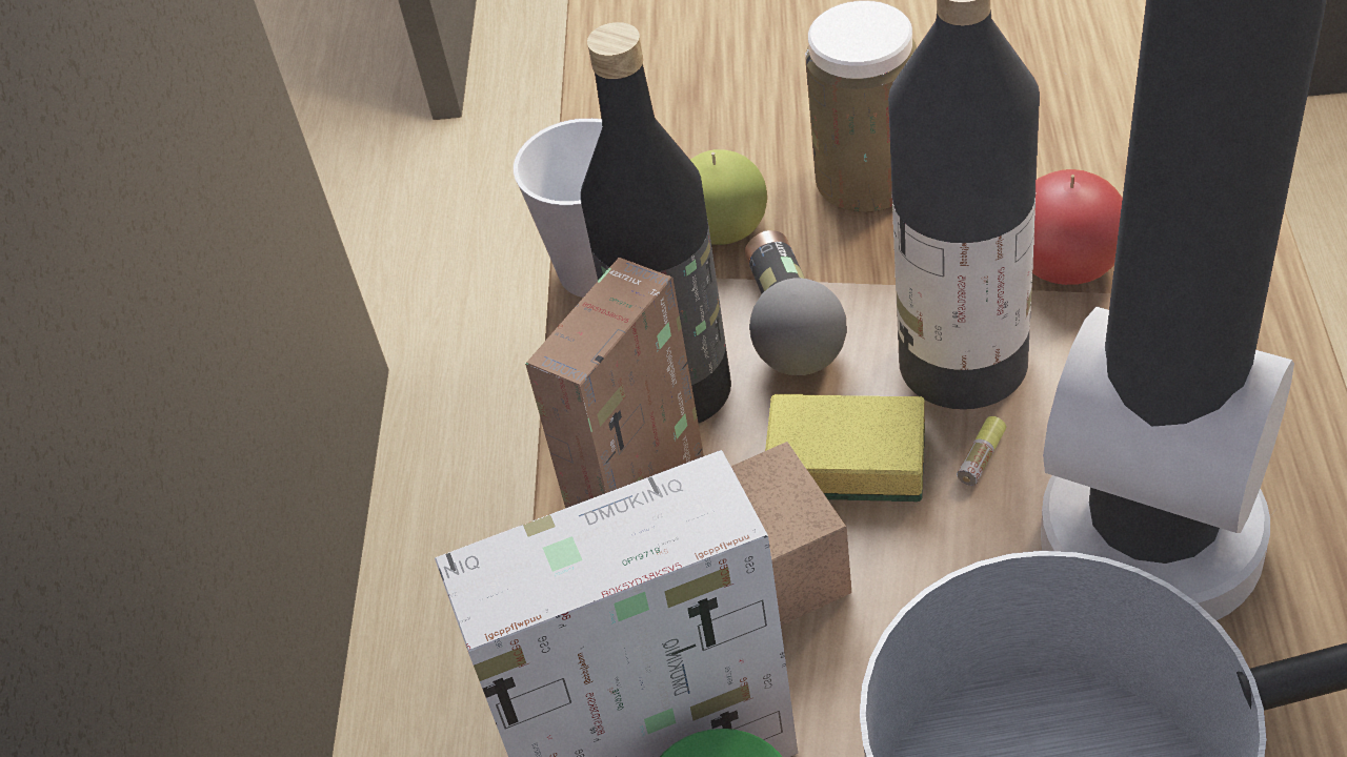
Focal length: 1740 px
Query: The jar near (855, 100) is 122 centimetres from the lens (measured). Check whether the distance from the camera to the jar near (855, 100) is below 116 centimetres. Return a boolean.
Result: false
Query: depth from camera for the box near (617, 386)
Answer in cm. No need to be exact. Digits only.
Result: 102
